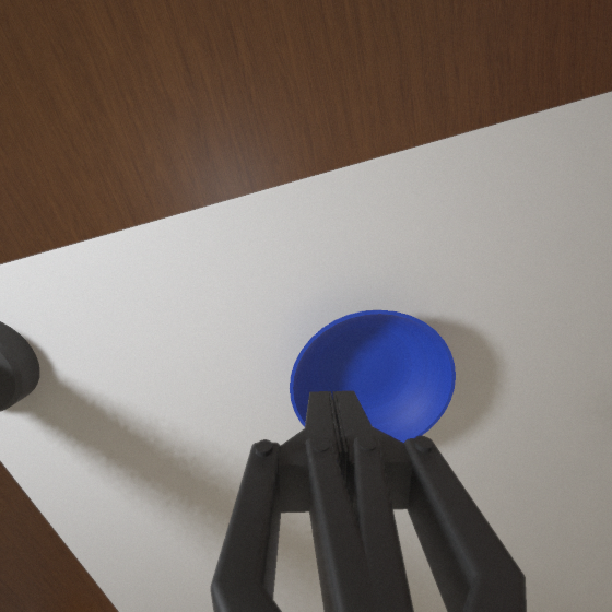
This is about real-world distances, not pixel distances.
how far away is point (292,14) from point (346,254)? ~107.1 centimetres
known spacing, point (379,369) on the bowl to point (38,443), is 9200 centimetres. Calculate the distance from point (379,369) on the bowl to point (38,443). I think there's been a mix-up: it looks like 35 centimetres, not 9200 centimetres.
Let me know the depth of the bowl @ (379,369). ~25.7 centimetres
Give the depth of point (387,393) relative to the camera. ~26.5 centimetres
